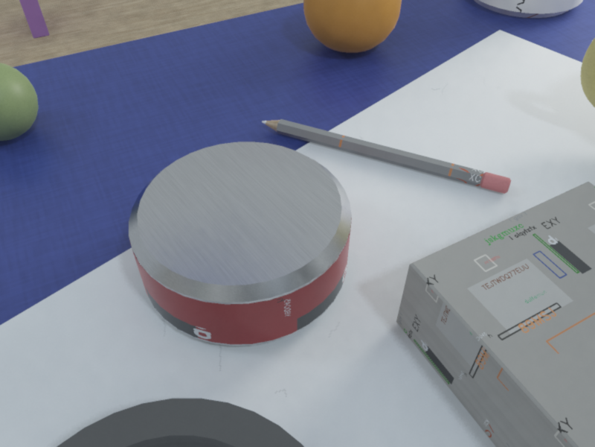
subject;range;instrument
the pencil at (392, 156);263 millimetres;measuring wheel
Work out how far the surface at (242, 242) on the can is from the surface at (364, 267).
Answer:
About 59 millimetres
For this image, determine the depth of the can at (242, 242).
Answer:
About 187 millimetres
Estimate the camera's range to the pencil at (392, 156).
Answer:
263 millimetres
